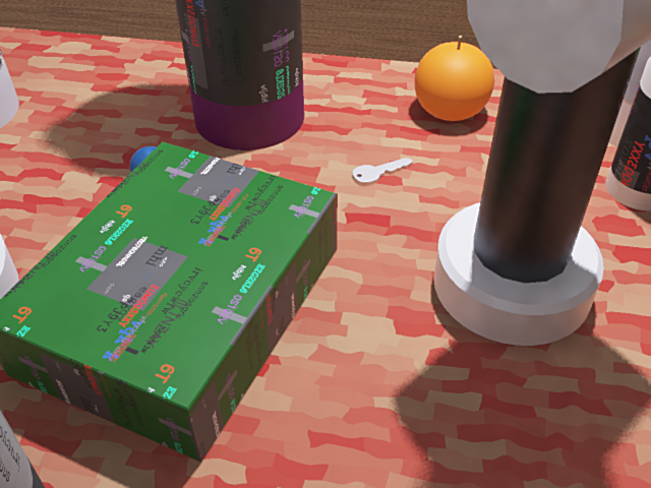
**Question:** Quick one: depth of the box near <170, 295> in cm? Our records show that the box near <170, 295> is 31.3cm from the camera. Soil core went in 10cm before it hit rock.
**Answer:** 31.3cm

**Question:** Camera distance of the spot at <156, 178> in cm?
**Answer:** ~37cm

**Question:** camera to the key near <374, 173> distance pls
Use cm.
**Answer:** ~43.2cm

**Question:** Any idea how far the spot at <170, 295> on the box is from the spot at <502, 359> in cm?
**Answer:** ~15.6cm

